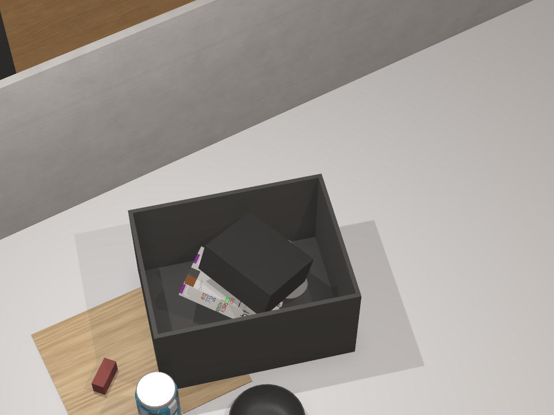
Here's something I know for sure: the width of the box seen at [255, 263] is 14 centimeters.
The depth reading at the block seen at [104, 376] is 183 centimeters.
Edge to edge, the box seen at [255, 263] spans 14 centimeters.
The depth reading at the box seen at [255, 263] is 179 centimeters.
